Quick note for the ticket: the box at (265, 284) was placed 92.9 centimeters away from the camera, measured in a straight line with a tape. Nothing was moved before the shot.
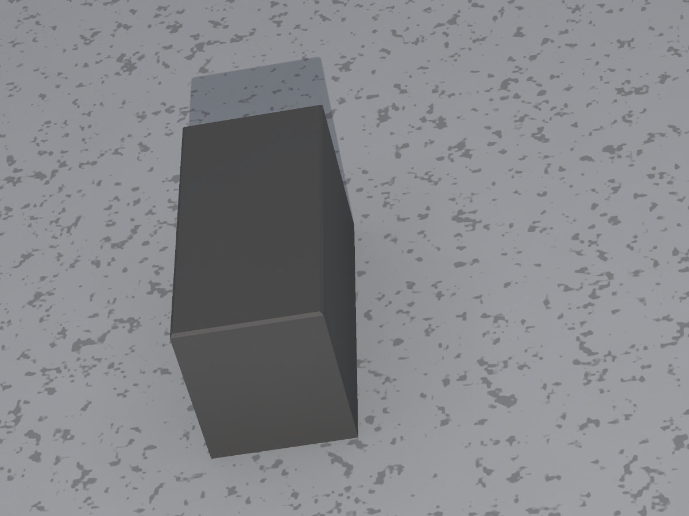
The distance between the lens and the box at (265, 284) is 92.9 centimeters.
